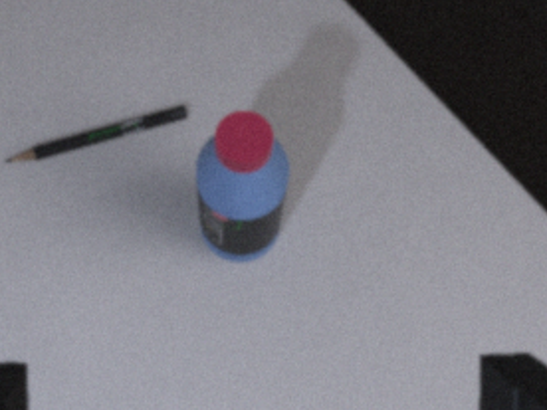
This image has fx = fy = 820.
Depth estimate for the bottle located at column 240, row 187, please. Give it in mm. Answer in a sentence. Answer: The z-distance from the camera to the bottle located at column 240, row 187 is 433 millimeters.
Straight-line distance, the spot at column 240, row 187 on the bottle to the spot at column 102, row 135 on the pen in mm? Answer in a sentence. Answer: The vector from the spot at column 240, row 187 on the bottle to the spot at column 102, row 135 on the pen has a length of 155 millimeters.
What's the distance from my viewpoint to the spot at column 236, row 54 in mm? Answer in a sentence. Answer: The depth of the spot at column 236, row 54 is 586 millimeters.
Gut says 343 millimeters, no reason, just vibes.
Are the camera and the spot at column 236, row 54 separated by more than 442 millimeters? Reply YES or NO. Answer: YES
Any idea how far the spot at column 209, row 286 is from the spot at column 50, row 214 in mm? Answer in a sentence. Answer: In the real scene, the spot at column 209, row 286 and the spot at column 50, row 214 are separated by 116 millimeters, point to point.
